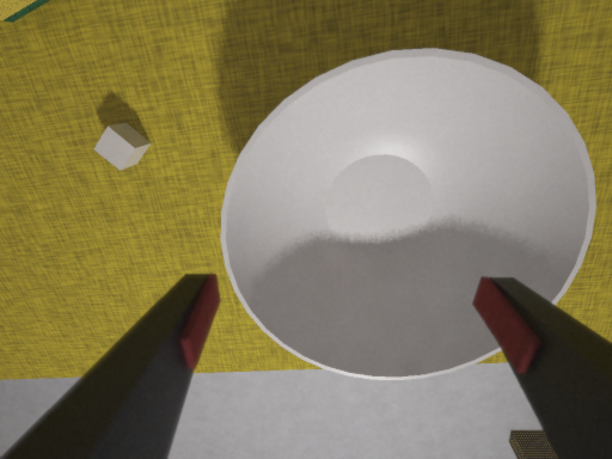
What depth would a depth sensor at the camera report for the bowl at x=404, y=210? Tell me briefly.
It's about 23.6 cm away.
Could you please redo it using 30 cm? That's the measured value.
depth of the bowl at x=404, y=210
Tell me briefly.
Based on your figure, 30 cm.
